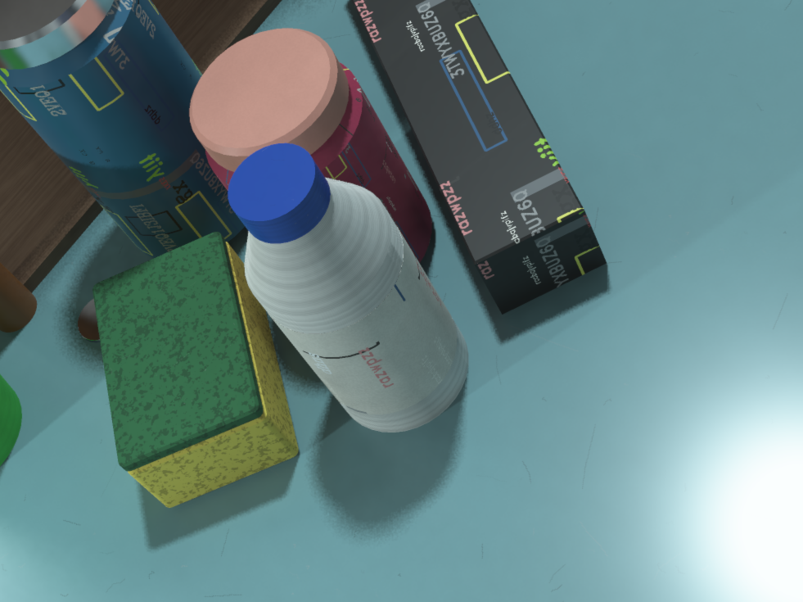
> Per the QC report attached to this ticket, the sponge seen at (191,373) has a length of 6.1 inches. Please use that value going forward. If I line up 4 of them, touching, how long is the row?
24.4 inches
